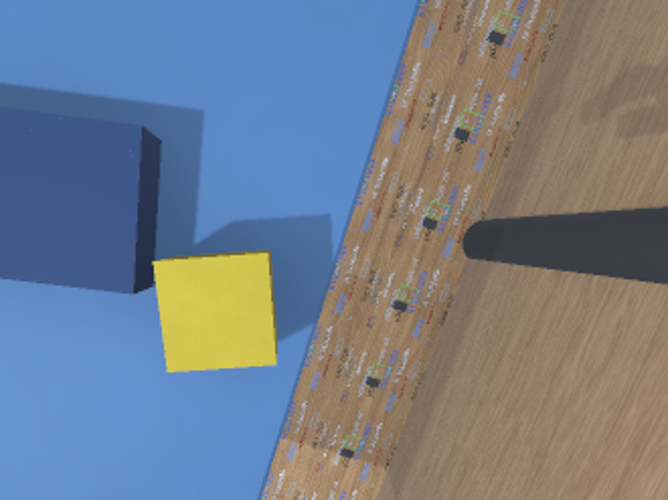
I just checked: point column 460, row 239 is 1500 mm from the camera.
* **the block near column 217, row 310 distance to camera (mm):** 259
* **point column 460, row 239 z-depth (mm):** 1500
